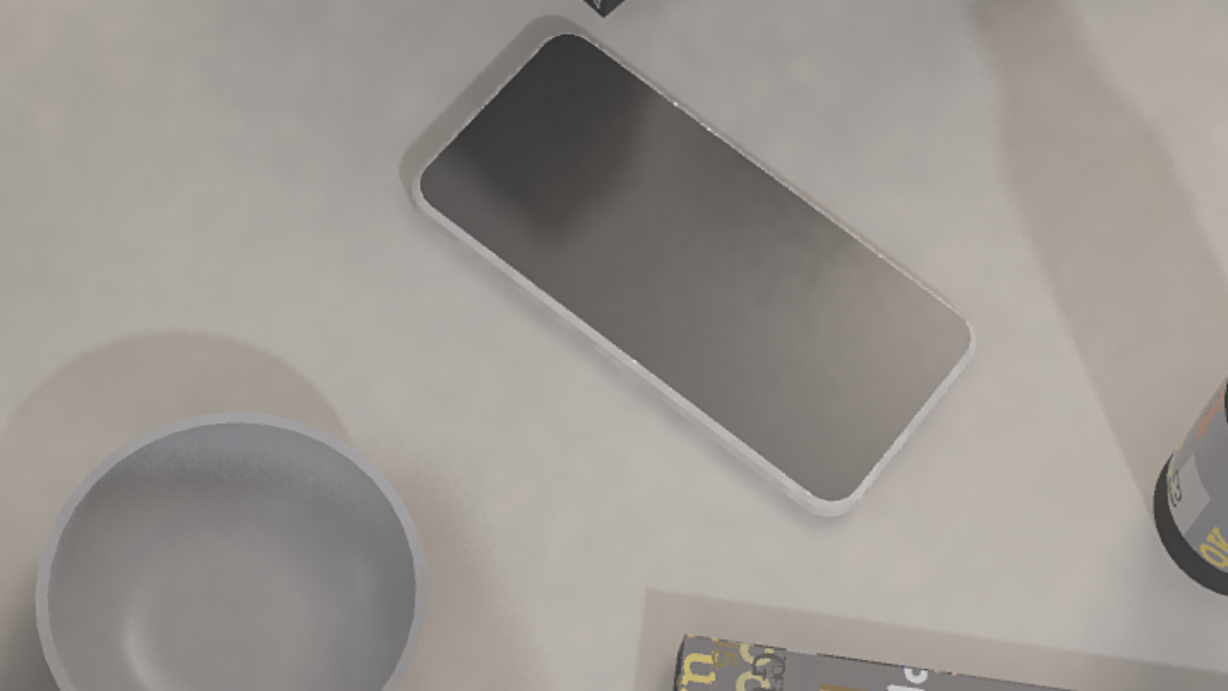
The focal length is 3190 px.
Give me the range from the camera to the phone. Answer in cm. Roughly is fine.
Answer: 91 centimeters
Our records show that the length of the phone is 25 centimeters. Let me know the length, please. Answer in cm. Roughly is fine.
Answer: 25 centimeters
